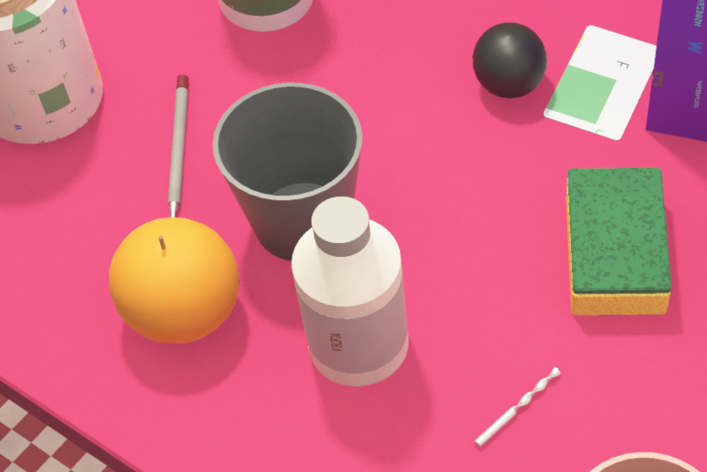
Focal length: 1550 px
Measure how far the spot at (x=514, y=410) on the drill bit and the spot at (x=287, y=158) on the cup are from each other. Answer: Approximately 21.8 centimeters
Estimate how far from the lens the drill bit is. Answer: Approximately 90.1 centimeters
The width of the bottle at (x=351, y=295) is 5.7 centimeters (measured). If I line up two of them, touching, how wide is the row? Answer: 11.4 centimeters
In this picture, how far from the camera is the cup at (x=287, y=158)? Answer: Approximately 95.7 centimeters
